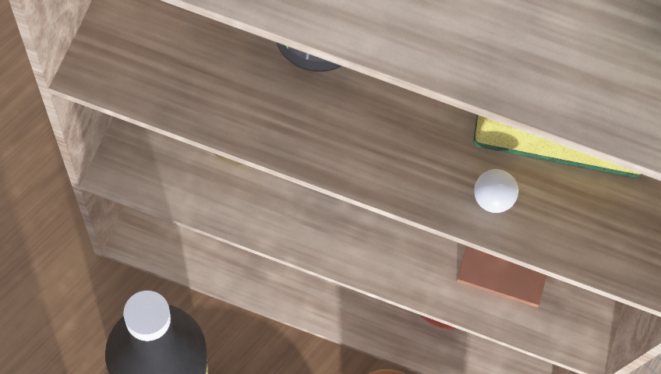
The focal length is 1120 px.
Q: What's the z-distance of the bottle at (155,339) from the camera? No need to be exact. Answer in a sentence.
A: That's 30 in.
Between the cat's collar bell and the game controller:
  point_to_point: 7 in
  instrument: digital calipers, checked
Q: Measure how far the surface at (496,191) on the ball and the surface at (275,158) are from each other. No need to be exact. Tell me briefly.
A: Straight line: 6 in.
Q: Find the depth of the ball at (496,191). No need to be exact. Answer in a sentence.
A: It's about 28 in away.
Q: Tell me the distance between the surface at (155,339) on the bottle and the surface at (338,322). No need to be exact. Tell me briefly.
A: Somewhere around 13 in.
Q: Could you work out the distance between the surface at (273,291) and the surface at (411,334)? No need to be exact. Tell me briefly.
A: Just about 5 in.
